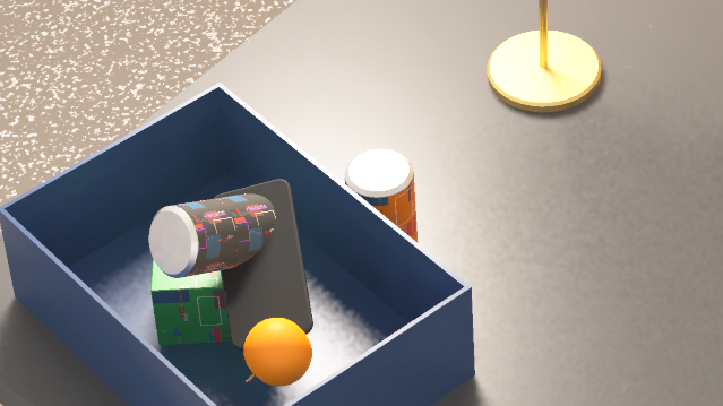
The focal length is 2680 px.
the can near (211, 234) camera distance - 2.42 metres
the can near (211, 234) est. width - 0.06 metres
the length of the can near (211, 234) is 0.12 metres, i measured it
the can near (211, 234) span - 0.12 metres
